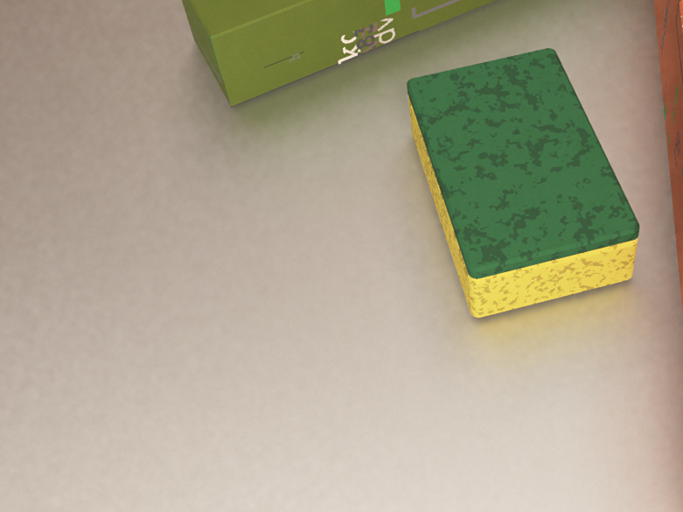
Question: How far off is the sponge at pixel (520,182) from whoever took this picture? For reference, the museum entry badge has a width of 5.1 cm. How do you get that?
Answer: Real size ≈ 6.0 cm
Edge pixels: (435, 206), (603, 151)
Apparent size = sqrt((603 - 435)^2 + (206 - 151)^2) = 177 px
Focal length ≈ 1060 px
Depth = focal length * real size / apparent size = 1060 * 6.0 / 177 = 35.9 cm
